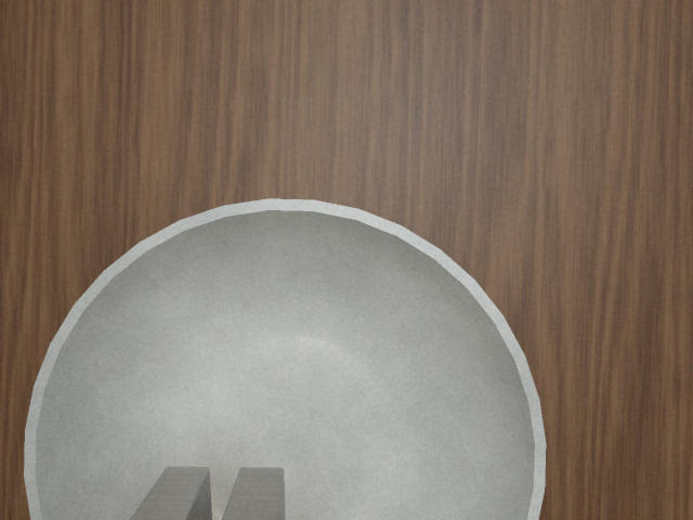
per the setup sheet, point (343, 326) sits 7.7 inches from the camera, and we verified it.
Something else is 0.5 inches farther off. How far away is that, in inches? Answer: It works out to 8.2 inches.
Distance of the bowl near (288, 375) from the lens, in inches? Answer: The camera is 7.7 inches from the bowl near (288, 375).
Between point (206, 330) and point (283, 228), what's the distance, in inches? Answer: I get 1.8 inches.
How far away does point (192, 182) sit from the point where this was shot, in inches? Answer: It's 7.8 inches away.
